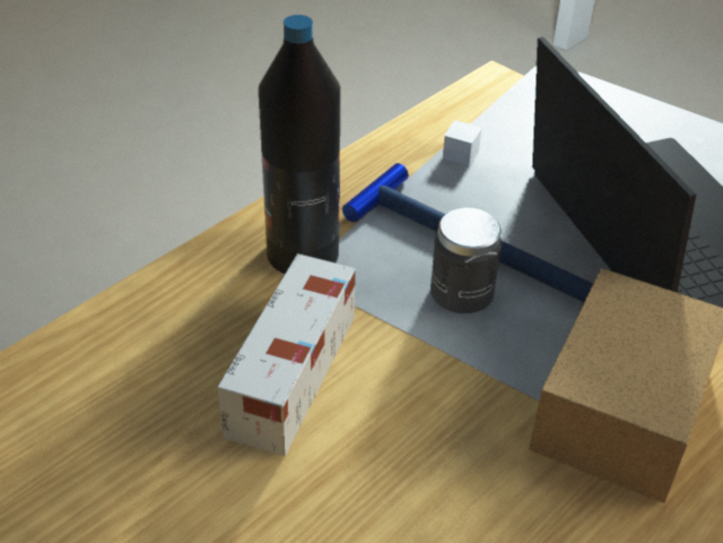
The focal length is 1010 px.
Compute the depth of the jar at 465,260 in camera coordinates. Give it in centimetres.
The depth of the jar at 465,260 is 110 cm.
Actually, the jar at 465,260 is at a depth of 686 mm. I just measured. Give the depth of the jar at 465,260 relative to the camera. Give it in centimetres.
Seen from the camera, the jar at 465,260 lies at a depth of 68.6 cm.
